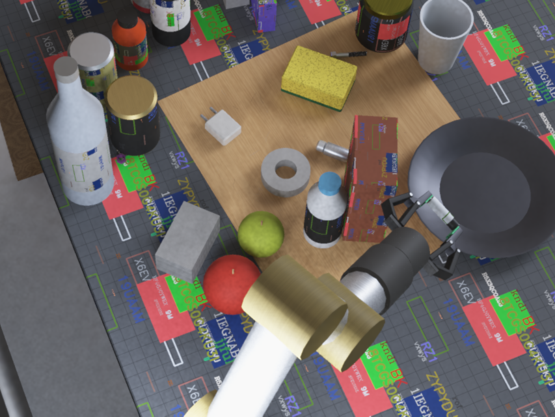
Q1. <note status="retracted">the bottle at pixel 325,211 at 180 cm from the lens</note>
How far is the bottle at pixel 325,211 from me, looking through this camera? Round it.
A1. 173 cm

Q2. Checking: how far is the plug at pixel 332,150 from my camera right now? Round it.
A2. 188 cm

